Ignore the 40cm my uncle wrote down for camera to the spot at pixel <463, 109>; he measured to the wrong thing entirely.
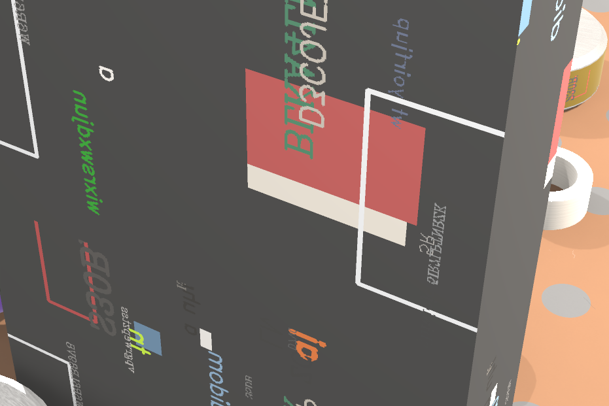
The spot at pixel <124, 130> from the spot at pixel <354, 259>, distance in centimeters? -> 8.8cm
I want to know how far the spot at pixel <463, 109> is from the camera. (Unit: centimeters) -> 33.4cm
